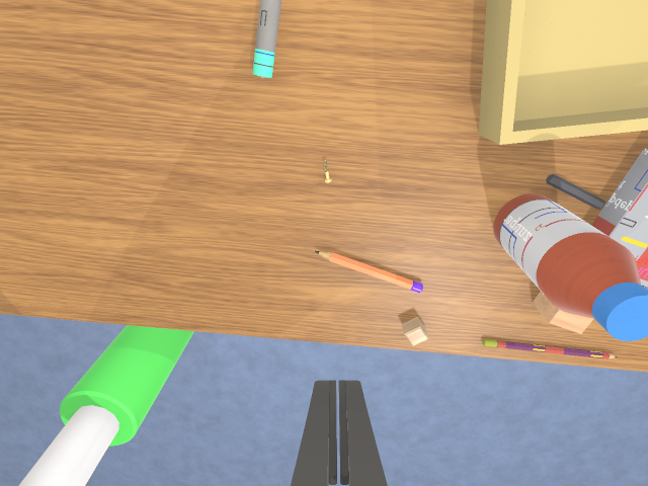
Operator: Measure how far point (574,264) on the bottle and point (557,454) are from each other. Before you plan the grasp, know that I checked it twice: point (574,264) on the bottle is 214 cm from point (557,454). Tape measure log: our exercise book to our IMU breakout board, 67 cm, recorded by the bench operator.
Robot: 214 cm
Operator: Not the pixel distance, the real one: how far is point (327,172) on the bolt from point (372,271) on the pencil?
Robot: 12 cm
